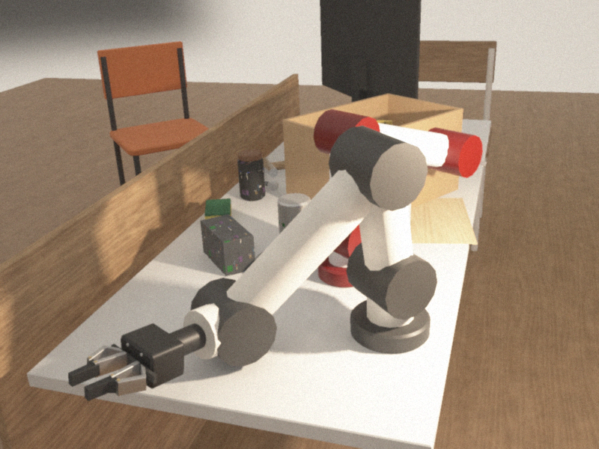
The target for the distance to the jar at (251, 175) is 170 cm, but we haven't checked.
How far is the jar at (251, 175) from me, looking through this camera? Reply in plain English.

Depth: 172.2 cm.

